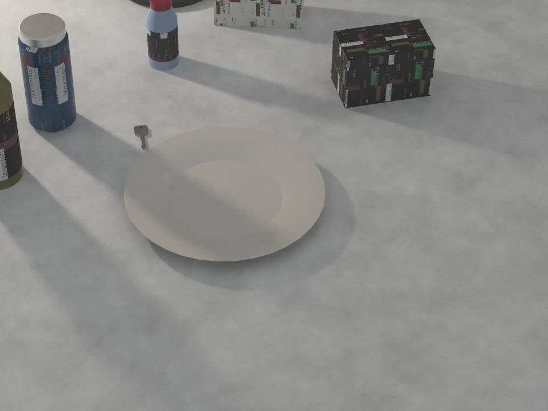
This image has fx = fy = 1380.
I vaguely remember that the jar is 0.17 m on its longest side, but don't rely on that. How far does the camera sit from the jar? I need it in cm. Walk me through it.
Actual size: about 15.9 cm
Opposite edges: (39, 13), (55, 131)
Apparent size = sqrt((55 - 39)^2 + (131 - 13)^2) = 119 px
Distance = focal length * actual size / apparent size = 1380 * 15.9 / 119 = 184.4 cm
